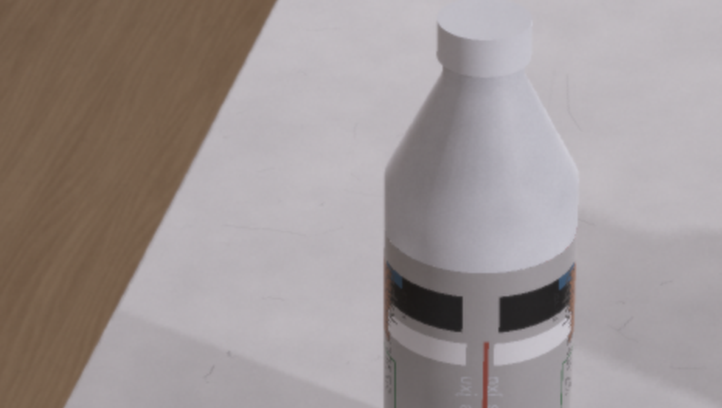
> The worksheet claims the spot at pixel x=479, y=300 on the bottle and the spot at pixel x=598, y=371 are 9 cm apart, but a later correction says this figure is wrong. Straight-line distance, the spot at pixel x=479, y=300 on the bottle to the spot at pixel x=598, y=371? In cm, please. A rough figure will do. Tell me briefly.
About 16 cm, straight-line.
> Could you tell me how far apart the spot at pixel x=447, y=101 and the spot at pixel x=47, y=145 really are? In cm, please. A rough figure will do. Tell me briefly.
They're about 196 cm apart.
